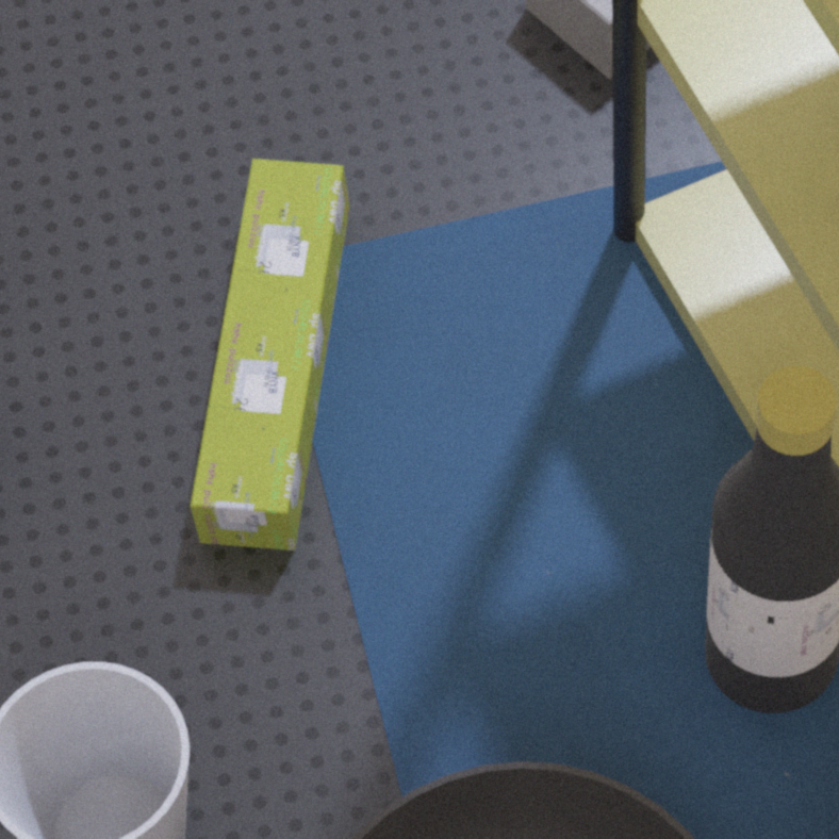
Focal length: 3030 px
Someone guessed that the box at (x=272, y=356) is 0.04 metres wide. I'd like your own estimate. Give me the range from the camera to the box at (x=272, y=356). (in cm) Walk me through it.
True span ≈ 4.9 cm
Edges: (219, 345), (324, 362)
Span in the image = sqrt((324 - 219)^2 + (362 - 345)^2) = 106 px
Depth = focal length * true span / span in the image = 3030 * 4.9 / 106 = 140.1 cm
